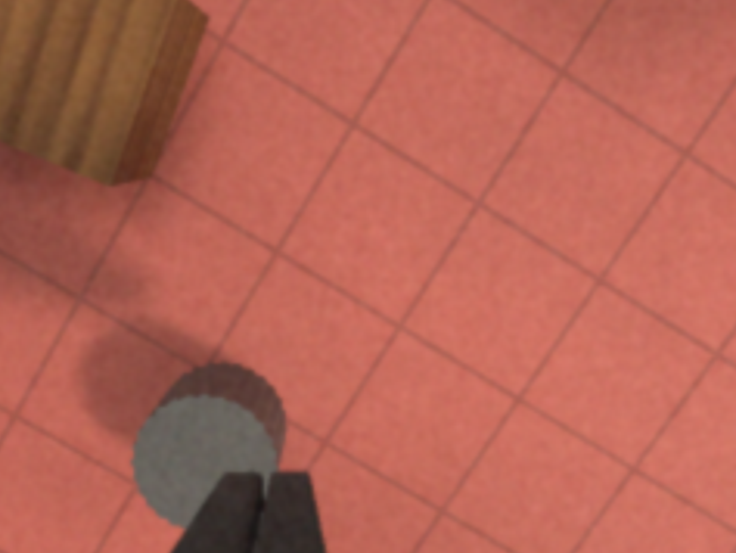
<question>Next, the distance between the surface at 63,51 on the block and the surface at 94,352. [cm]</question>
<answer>6.8 centimetres</answer>
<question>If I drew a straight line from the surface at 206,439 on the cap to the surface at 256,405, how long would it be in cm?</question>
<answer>1.2 centimetres</answer>
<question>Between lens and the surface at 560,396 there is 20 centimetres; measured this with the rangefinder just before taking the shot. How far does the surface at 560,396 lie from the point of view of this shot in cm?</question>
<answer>20 centimetres</answer>
